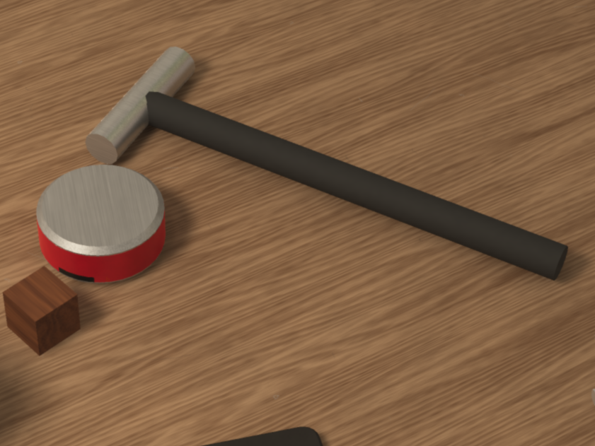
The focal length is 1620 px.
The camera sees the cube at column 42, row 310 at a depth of 1009 mm.
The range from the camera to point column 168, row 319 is 1053 mm.
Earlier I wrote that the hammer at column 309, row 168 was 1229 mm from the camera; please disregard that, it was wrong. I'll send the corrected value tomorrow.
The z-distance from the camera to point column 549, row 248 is 1074 mm.
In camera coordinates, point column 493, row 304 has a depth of 1072 mm.
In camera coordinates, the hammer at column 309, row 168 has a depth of 1125 mm.
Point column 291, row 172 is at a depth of 1131 mm.
